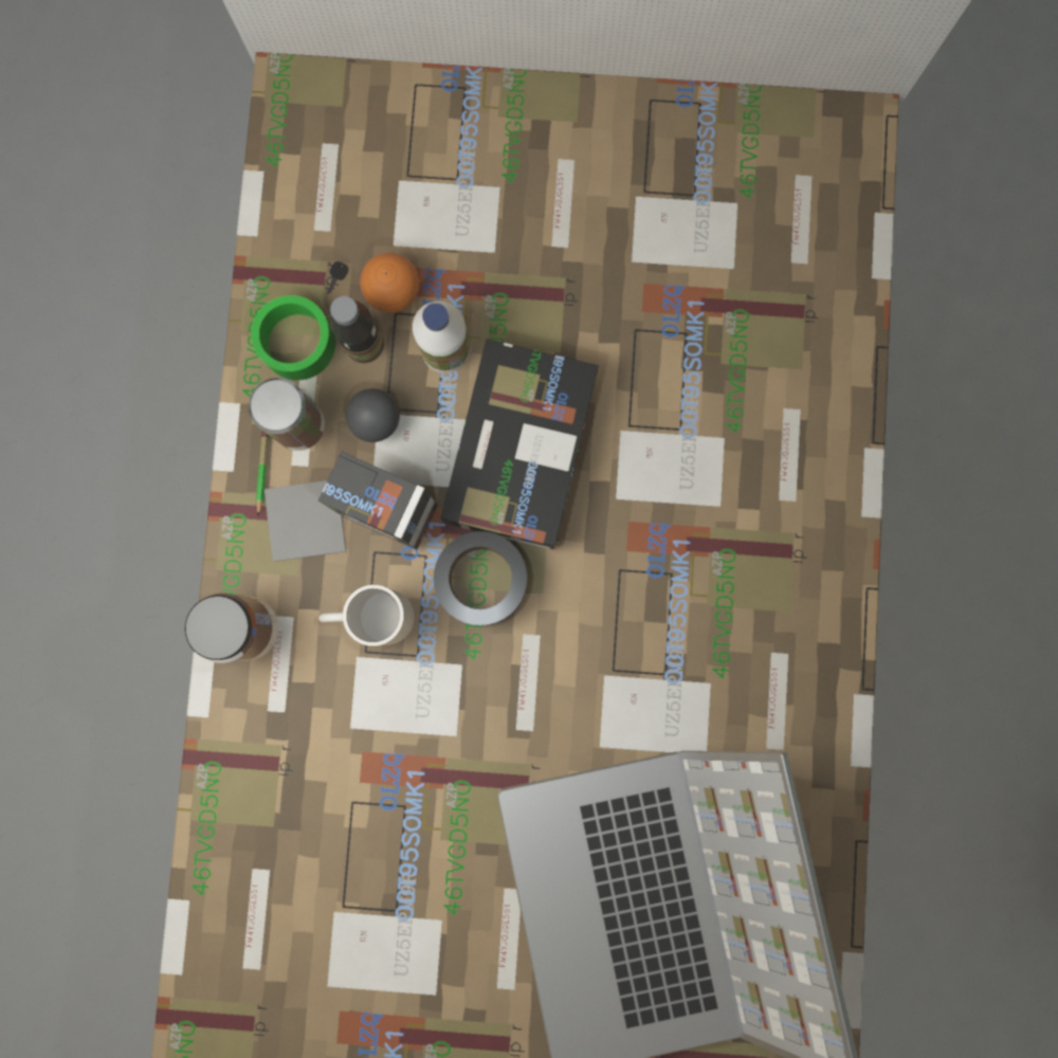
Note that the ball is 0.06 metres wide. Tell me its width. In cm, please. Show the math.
Real size = 6.0 cm (from the question)
There's nothing to calculate: the width is 6.0 cm.
